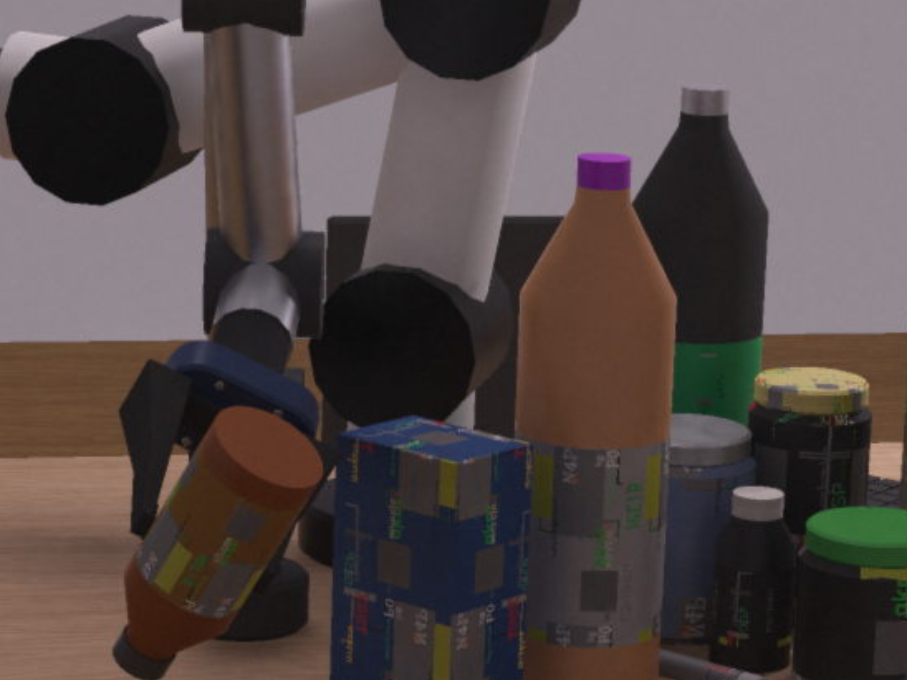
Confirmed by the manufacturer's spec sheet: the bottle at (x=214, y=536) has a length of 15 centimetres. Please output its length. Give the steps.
Actual size ~ 15.0 cm, as given
Answer: 15.0 cm
